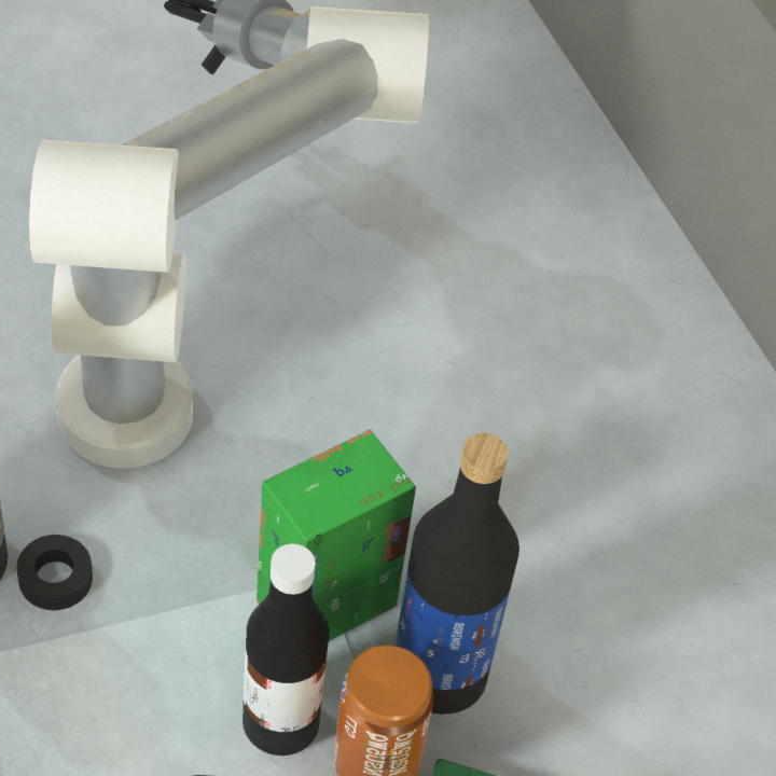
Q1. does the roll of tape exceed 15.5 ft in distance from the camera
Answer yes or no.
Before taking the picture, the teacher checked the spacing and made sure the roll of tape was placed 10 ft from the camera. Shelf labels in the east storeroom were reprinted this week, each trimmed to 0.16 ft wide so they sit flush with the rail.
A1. No.

